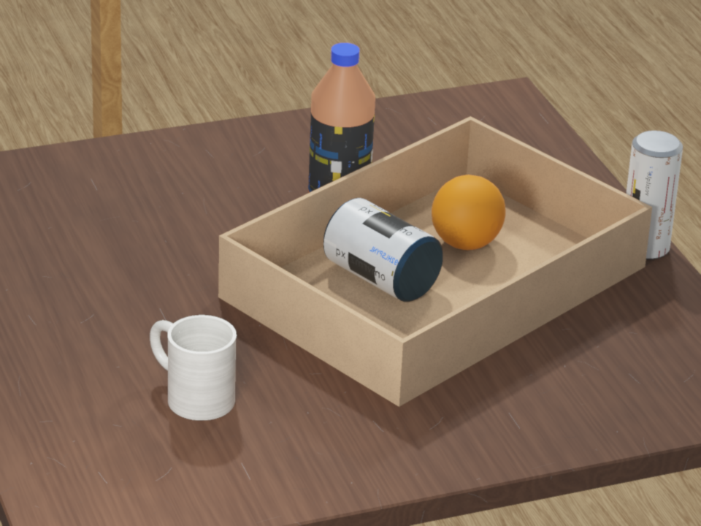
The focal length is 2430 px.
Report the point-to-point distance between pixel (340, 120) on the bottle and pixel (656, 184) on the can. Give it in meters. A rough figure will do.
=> 0.3 m
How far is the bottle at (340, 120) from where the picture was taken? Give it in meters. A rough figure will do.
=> 2.6 m
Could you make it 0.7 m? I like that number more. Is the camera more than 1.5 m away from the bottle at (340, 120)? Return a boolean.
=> true
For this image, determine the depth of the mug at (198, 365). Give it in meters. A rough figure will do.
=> 2.3 m
